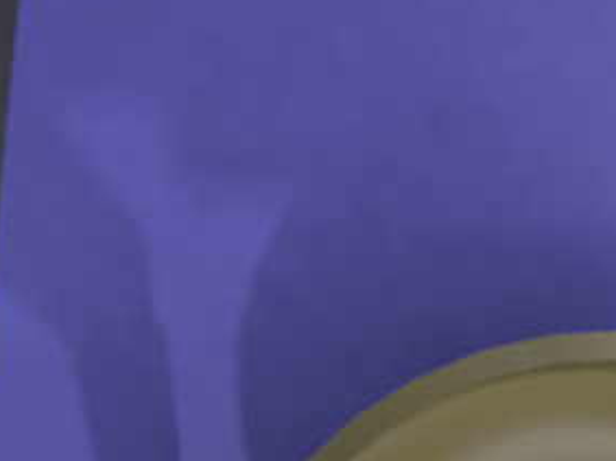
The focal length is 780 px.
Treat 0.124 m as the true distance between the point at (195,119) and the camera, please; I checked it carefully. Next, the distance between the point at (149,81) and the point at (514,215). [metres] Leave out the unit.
0.061

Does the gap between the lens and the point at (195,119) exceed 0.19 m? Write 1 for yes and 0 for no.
0

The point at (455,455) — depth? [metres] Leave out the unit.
0.121

